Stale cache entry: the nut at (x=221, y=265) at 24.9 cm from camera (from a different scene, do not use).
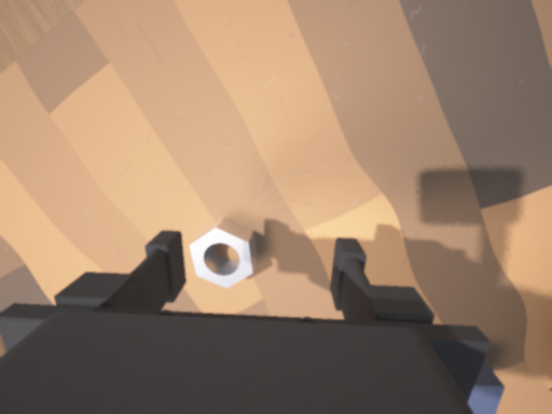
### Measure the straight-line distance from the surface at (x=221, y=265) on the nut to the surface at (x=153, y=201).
6.6 cm.

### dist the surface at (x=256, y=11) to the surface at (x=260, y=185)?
9.7 cm.

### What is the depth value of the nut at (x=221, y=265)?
18.3 cm.

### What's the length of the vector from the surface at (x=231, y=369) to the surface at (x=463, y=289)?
20.1 cm.

